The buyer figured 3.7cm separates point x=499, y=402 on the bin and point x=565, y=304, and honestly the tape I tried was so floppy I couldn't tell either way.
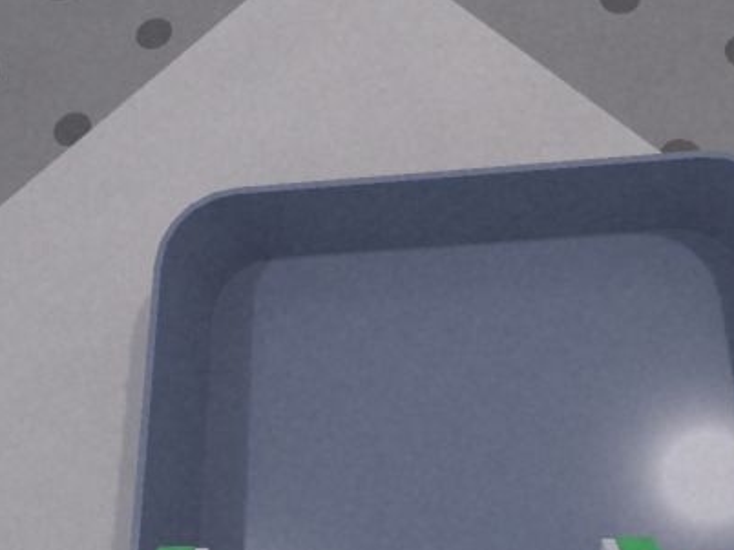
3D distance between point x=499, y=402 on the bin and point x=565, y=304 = 4.2cm
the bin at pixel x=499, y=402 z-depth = 29.1cm
